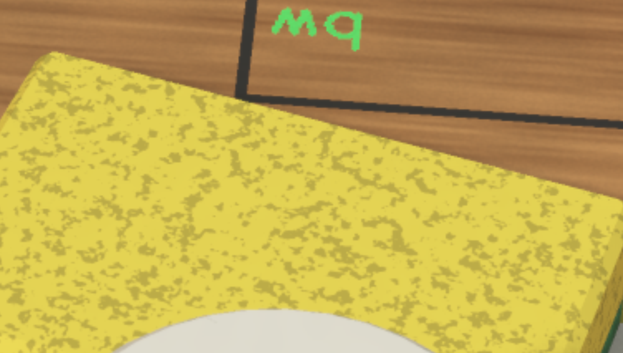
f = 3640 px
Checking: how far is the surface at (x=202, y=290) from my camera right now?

56.3 centimetres

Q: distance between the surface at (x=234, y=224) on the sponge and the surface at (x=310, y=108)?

6.5 centimetres

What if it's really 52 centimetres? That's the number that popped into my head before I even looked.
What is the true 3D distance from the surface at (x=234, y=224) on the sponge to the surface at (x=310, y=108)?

6.5 centimetres

